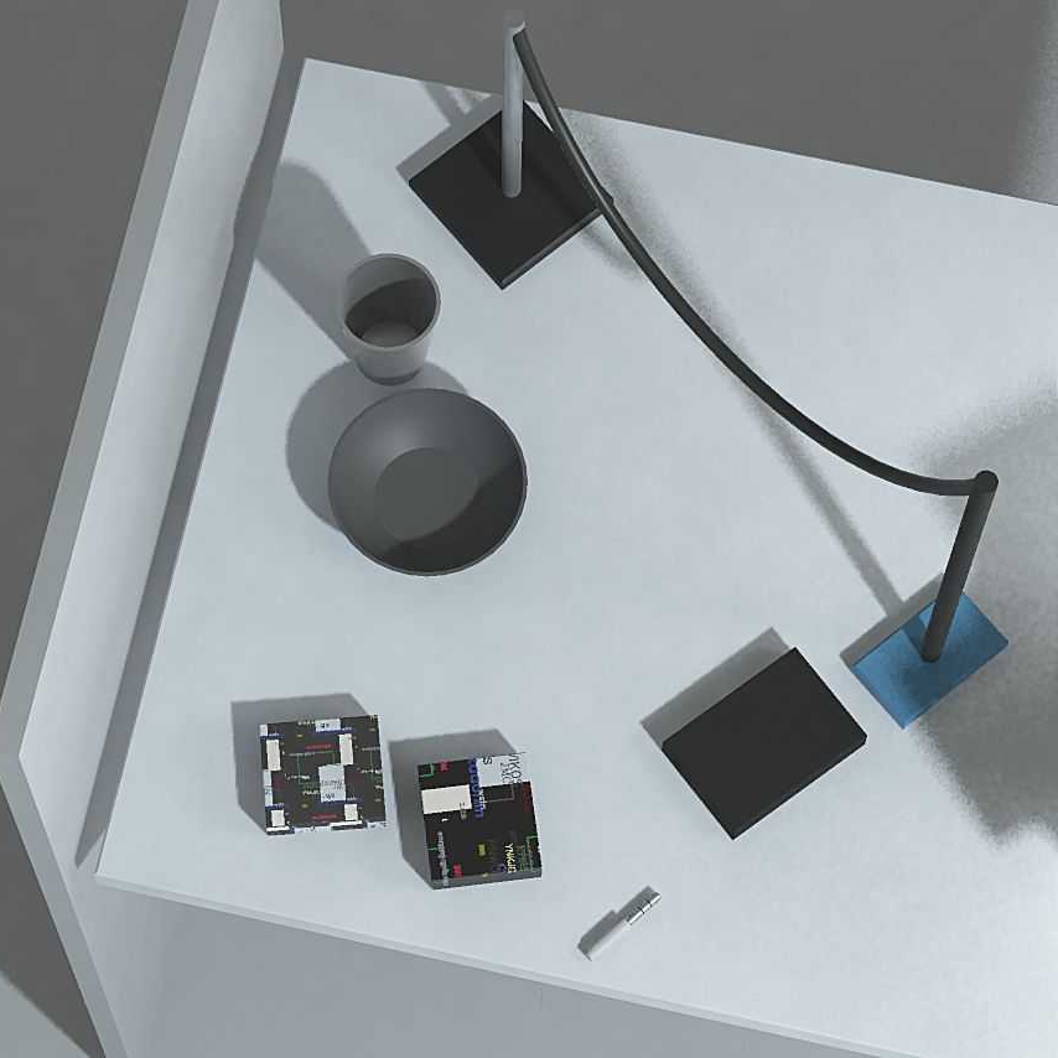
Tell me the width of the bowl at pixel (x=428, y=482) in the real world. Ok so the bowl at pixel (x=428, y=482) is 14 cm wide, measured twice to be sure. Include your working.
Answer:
True size ≈ 14.0 cm (your figure)
So the width is 14.0 cm.
